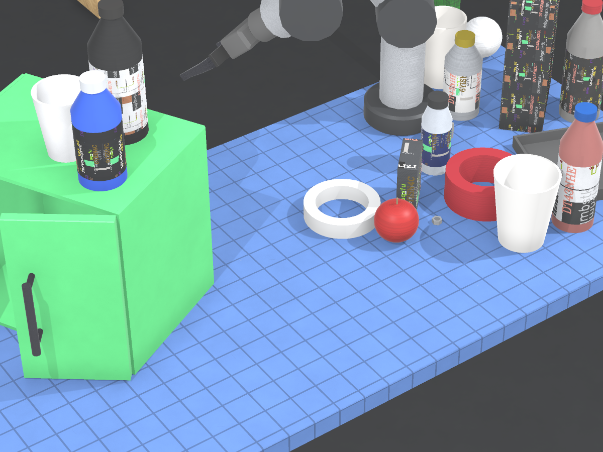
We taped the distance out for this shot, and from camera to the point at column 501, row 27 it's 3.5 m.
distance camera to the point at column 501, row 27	3.5 m.
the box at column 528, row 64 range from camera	1.84 m.
